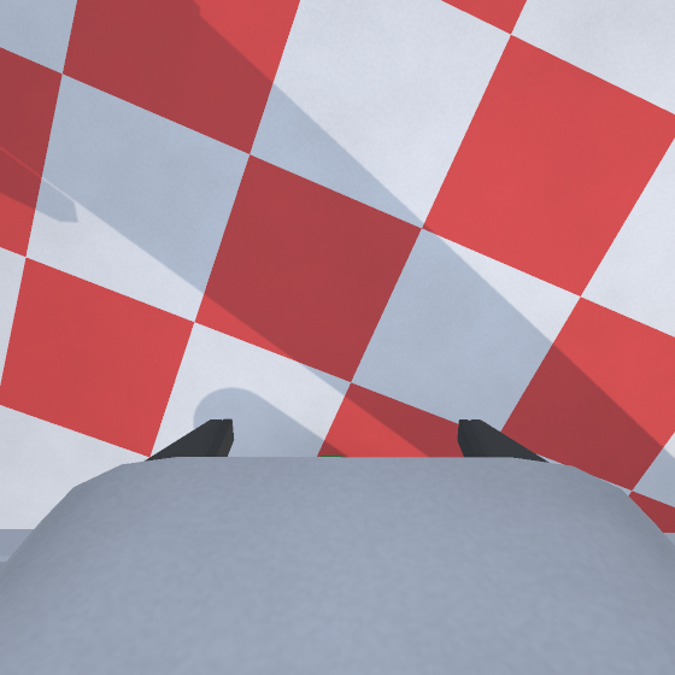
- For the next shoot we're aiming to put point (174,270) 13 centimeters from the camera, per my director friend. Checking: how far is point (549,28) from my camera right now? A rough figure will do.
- 13 centimeters
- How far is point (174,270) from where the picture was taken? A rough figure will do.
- 16 centimeters
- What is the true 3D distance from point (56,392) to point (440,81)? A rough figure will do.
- 16 centimeters
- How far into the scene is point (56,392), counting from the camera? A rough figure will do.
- 17 centimeters
